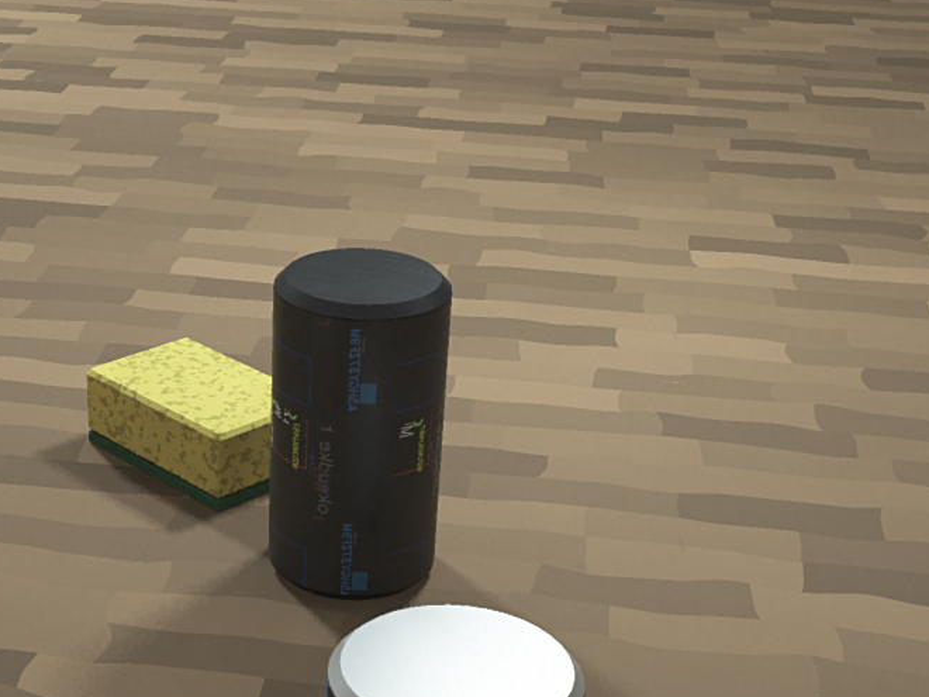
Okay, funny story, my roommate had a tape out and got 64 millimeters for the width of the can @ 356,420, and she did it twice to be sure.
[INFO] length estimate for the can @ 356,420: 132 millimeters
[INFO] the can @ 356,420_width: 64 millimeters
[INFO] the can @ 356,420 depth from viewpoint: 670 millimeters
